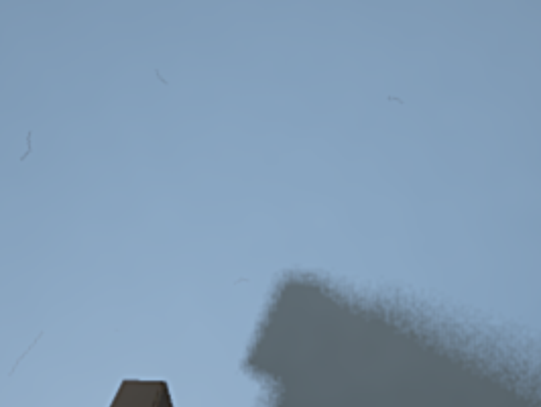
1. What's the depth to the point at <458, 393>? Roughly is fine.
The camera is 15 cm from the point at <458, 393>.
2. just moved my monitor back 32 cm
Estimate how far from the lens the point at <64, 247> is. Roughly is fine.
Maybe 19 cm.
